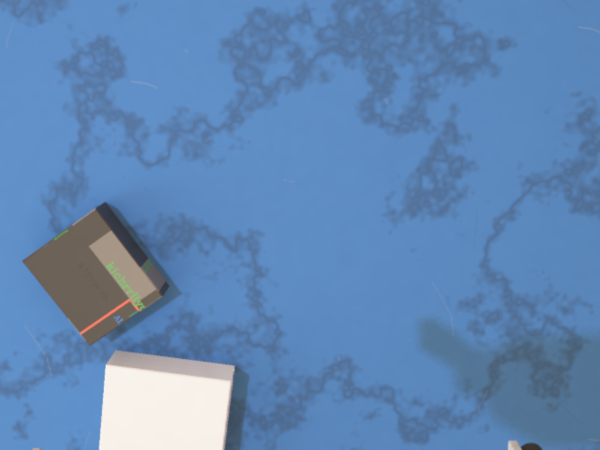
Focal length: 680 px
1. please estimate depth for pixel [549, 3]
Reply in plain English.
Relative to the camera, pixel [549, 3] sits at a depth of 442 mm.
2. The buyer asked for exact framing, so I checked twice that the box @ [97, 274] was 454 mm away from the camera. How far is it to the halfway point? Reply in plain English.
That would be 227 mm.
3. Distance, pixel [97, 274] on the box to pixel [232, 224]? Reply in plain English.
The segment joining pixel [97, 274] on the box and pixel [232, 224] has a length of 97 mm.
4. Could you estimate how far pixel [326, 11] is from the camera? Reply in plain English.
The camera is separated from pixel [326, 11] by 442 mm.
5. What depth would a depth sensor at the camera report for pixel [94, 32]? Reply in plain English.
The z-distance from the camera to pixel [94, 32] is 445 mm.
